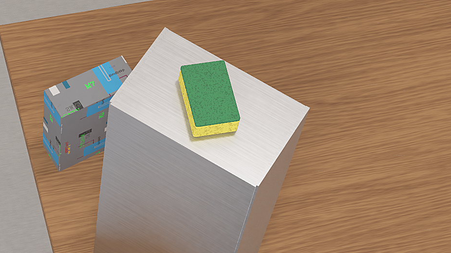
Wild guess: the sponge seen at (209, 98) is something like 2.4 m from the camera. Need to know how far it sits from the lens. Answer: 2.09 m
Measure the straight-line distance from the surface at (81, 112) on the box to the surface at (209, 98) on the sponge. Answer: 0.49 m
